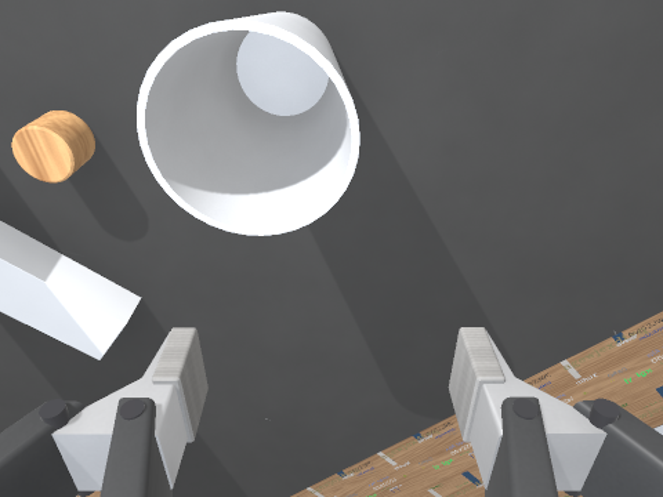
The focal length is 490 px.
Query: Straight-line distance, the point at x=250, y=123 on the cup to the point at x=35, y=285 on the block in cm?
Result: About 18.6 cm
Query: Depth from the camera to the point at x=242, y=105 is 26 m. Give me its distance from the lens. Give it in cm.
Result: Roughly 26.2 cm. The 26 m figure must have the wrong number or unit.
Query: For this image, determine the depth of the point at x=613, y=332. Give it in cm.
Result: About 36.1 cm
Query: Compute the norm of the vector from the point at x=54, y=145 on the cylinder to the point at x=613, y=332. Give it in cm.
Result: About 38.9 cm
